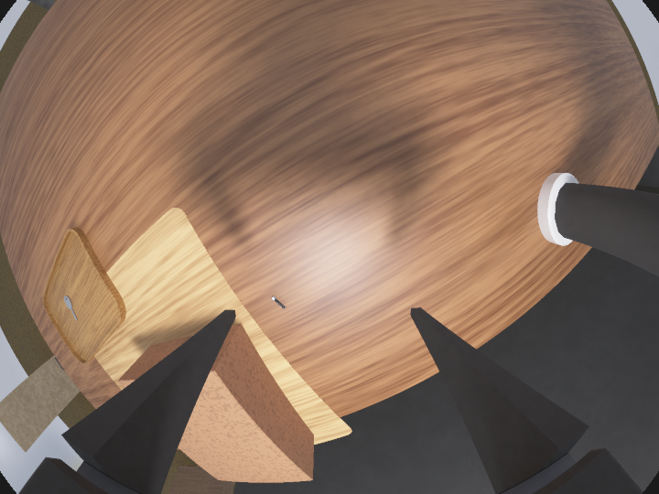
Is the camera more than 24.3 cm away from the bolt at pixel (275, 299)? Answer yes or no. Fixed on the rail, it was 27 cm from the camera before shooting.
Yes.

